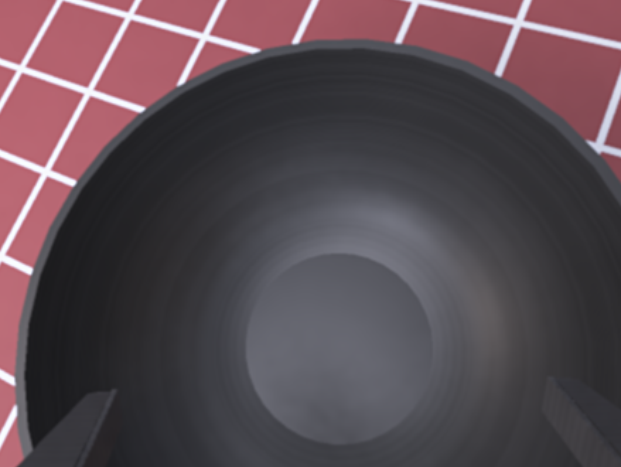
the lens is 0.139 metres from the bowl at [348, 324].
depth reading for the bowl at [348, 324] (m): 0.139
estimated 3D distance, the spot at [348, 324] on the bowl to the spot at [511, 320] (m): 0.04
